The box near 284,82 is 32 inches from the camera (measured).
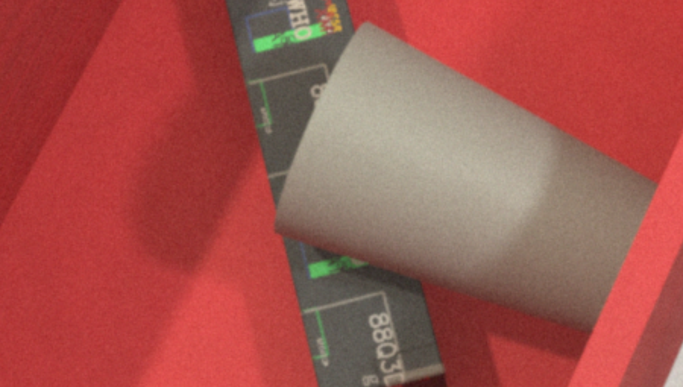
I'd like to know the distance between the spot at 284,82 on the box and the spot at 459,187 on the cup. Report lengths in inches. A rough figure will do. 4 inches
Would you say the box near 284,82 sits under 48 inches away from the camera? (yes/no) Yes
